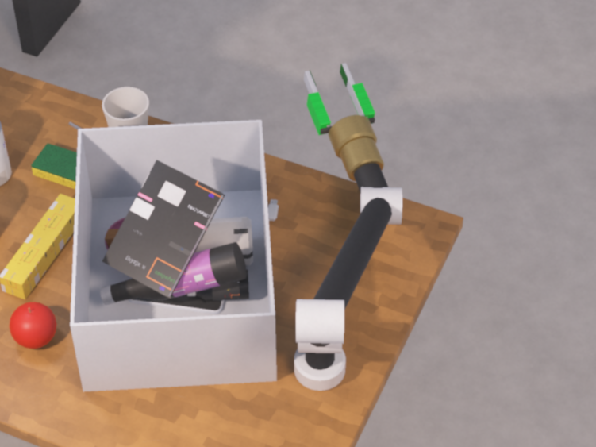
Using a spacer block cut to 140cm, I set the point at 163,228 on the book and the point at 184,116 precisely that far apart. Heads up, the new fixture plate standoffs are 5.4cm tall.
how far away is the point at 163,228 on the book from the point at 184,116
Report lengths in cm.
140 centimeters.
